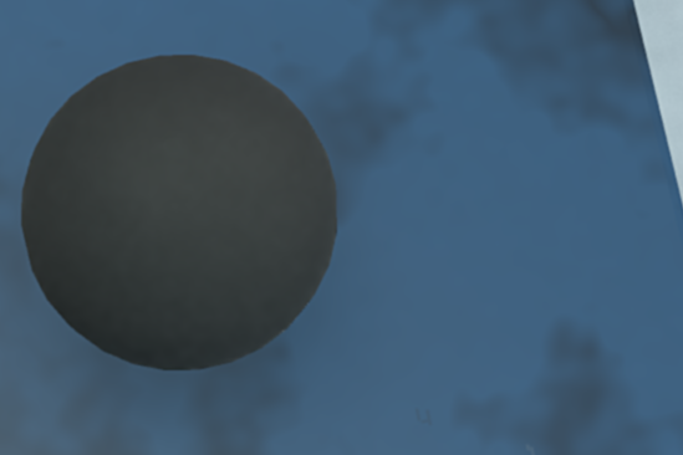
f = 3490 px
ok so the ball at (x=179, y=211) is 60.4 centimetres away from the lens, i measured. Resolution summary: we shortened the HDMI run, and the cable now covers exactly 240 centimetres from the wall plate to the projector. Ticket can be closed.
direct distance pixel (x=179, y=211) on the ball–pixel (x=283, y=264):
2.2 centimetres
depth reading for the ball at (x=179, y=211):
60.4 centimetres
